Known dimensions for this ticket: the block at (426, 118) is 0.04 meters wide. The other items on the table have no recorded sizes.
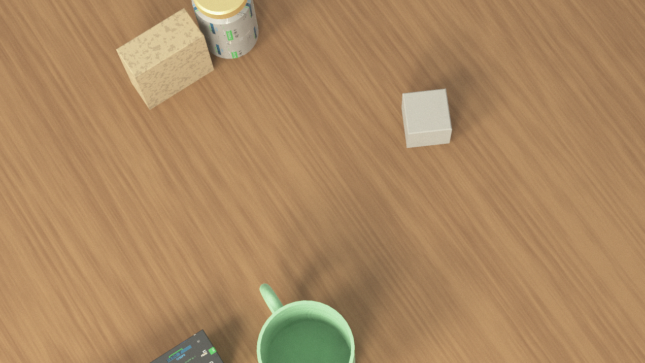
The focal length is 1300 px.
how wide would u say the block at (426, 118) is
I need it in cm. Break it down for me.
Actual size = 4.0 cm (from the question)
There's nothing to calculate: the width is 4.0 cm.
